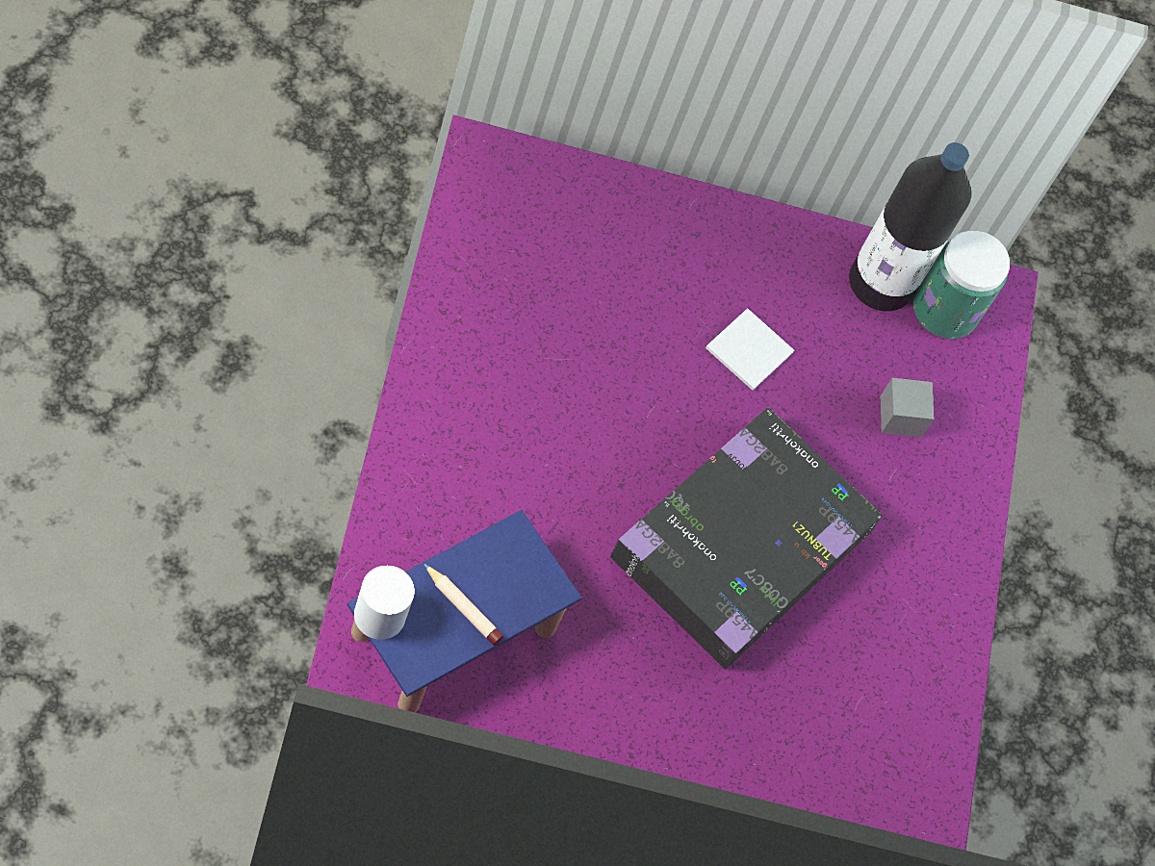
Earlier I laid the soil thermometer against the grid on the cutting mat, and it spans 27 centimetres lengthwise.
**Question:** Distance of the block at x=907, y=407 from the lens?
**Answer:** Roughly 331 centimetres.

